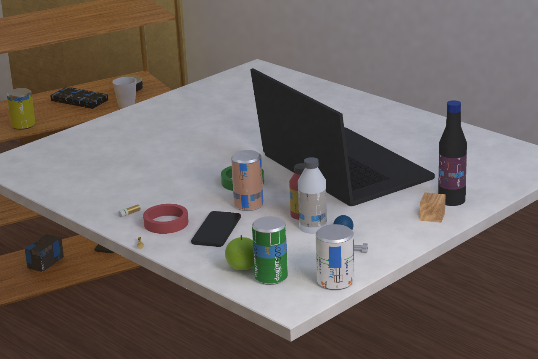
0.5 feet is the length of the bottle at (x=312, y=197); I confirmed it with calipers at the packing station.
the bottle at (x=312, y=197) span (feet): 0.5
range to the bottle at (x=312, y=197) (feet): 8
